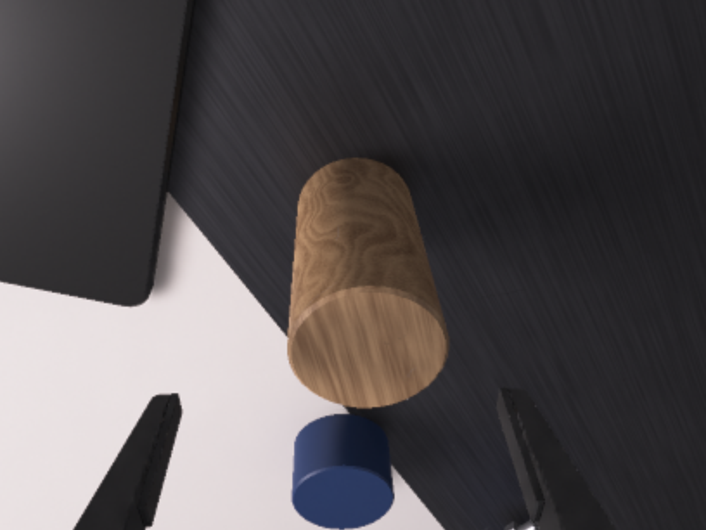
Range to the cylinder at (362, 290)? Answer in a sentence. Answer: The cylinder at (362, 290) is at a depth of 14.6 centimetres.
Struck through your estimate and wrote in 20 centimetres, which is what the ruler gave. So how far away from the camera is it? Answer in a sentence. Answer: The camera is separated from the cylinder at (362, 290) by 20 centimetres.
